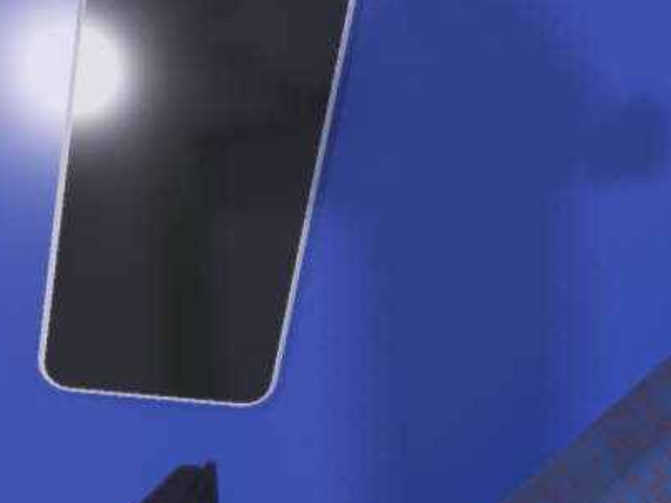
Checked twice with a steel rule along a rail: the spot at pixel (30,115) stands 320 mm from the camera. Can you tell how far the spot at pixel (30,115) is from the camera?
320 mm
